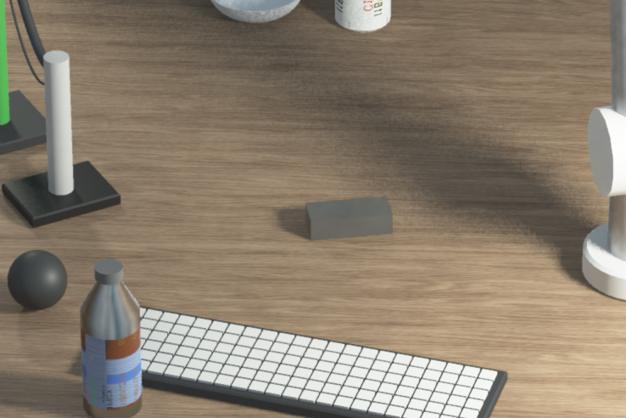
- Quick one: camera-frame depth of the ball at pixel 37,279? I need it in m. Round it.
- 4.2 m
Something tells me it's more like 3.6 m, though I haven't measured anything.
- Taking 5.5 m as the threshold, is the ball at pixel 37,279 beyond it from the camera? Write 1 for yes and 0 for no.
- 0
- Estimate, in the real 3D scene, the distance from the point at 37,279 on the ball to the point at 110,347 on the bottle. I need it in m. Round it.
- 0.2 m
